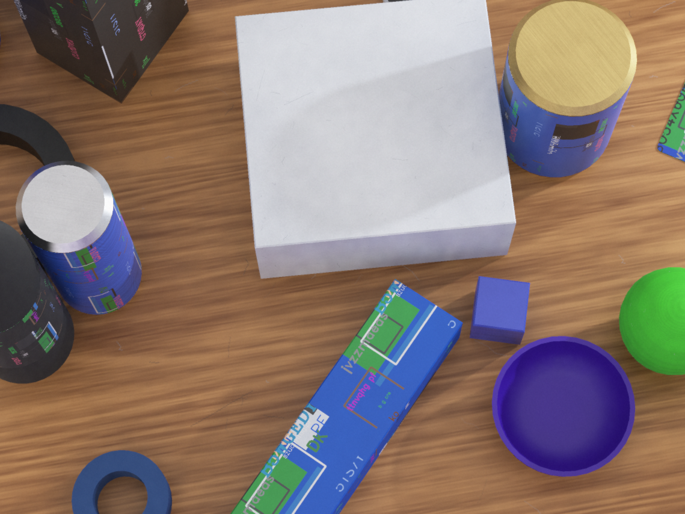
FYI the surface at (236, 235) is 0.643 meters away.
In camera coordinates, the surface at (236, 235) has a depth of 0.643 meters.
